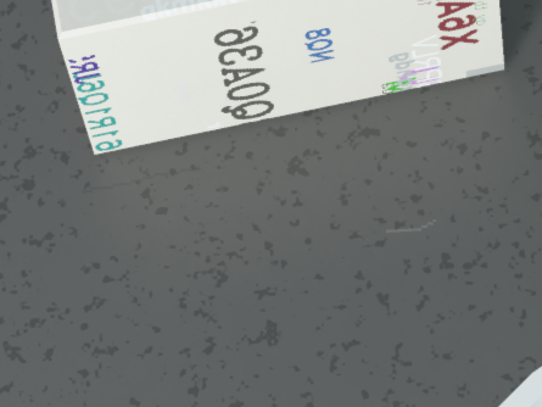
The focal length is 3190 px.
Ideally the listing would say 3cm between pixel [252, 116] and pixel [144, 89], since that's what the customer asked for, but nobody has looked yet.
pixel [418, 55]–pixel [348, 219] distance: 3cm
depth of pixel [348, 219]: 53cm
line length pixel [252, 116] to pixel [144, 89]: 2cm
